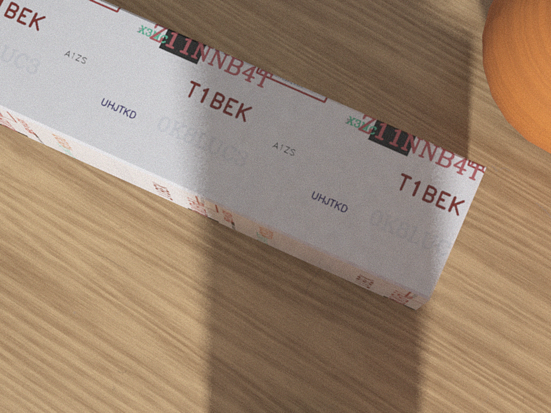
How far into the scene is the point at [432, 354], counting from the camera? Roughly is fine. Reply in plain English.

Looks like 0.35 meters.

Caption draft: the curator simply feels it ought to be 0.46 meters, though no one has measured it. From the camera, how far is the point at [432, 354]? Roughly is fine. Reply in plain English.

Roughly 0.35 meters from the viewpoint.

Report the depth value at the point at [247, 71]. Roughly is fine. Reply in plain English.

Roughly 0.33 meters from the viewpoint.

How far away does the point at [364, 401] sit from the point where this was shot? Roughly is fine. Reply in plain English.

I'd estimate 0.35 meters.

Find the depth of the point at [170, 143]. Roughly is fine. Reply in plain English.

The camera is 0.33 meters from the point at [170, 143].

